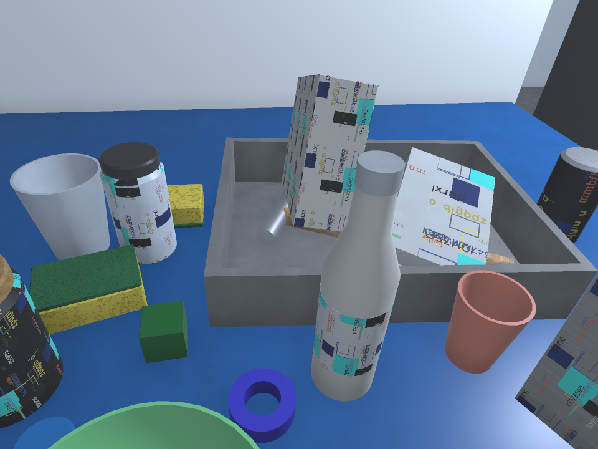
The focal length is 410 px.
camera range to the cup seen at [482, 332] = 36.4 centimetres
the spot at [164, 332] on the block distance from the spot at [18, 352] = 11.2 centimetres
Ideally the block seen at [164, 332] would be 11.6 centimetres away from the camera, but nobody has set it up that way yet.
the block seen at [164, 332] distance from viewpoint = 38.2 centimetres
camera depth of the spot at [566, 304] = 45.5 centimetres
